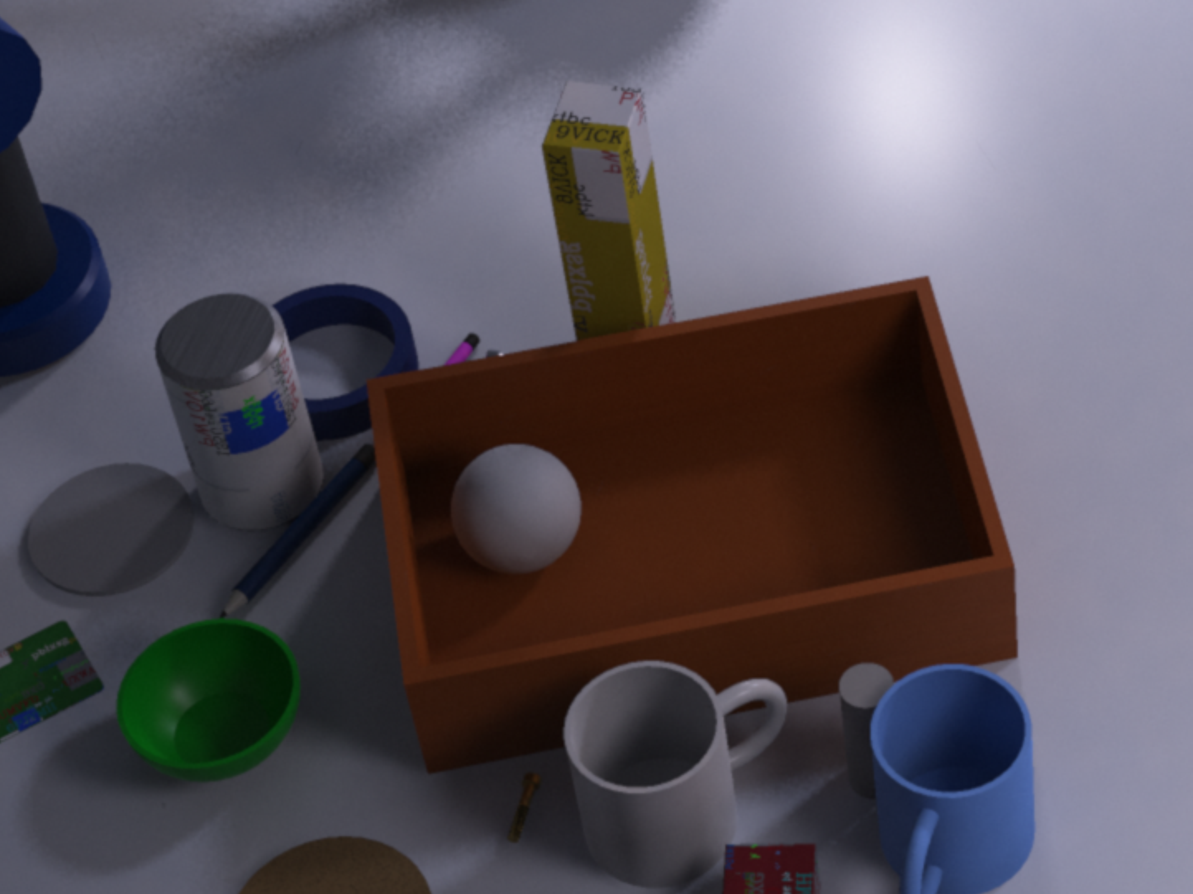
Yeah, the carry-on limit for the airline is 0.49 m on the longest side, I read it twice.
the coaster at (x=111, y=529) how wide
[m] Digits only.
0.09

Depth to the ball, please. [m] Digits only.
1.62

